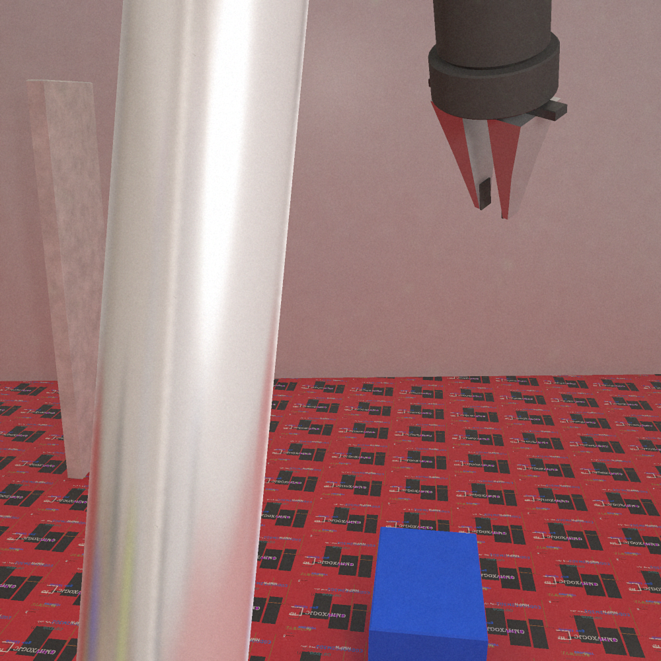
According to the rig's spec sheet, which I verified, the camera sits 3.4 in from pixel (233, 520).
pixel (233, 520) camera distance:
3.4 in
